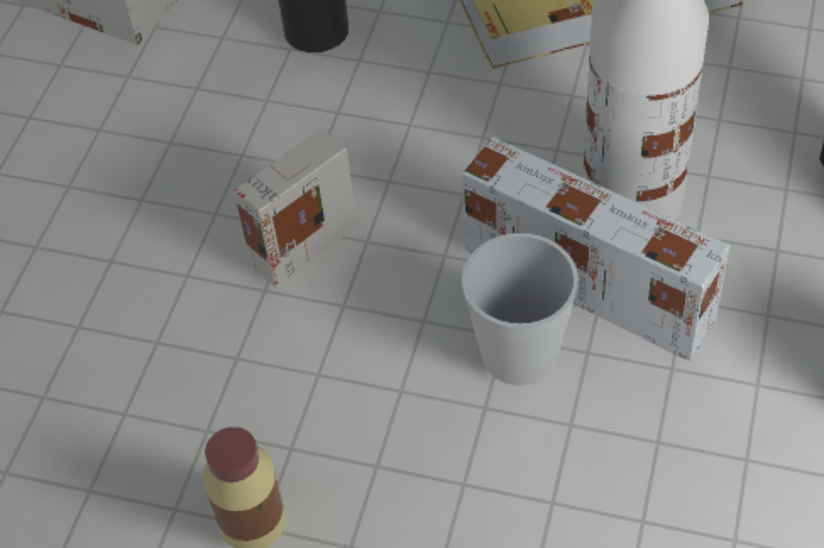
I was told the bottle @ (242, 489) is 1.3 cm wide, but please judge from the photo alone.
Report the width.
About 3.9 cm

